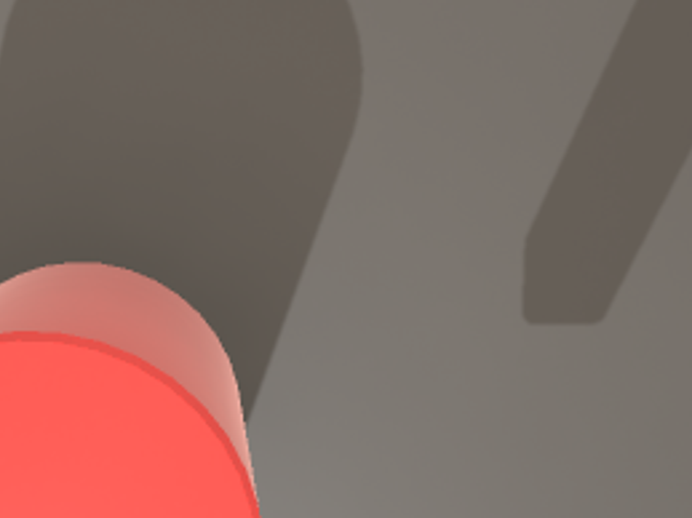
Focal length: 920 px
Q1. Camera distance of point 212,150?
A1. It's roughly 14.7 centimeters from the lens.

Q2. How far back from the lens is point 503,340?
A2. It's about 16.1 centimeters away.

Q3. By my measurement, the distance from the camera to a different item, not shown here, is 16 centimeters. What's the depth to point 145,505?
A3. I'd say 10.3 centimeters.

